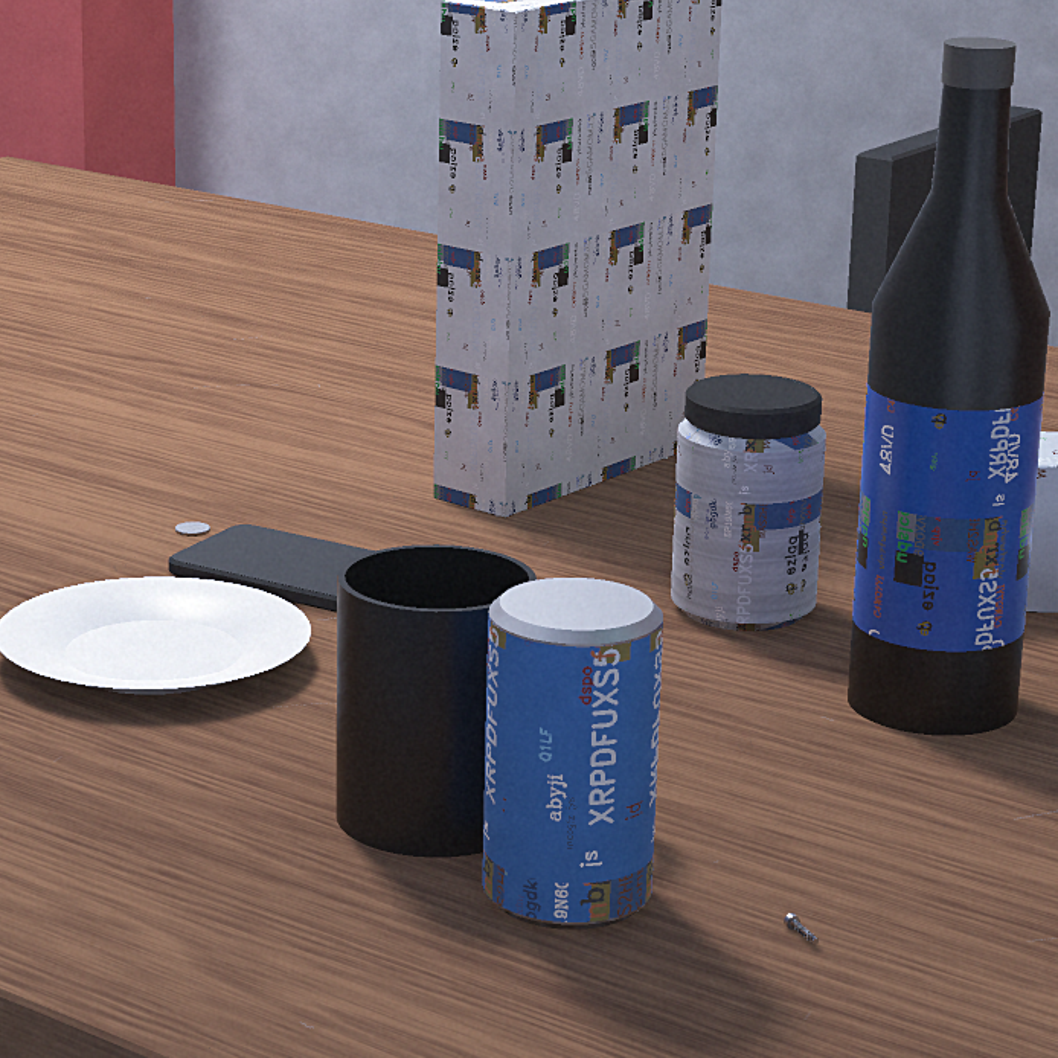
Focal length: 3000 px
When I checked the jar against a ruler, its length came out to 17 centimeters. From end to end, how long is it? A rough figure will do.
17 centimeters
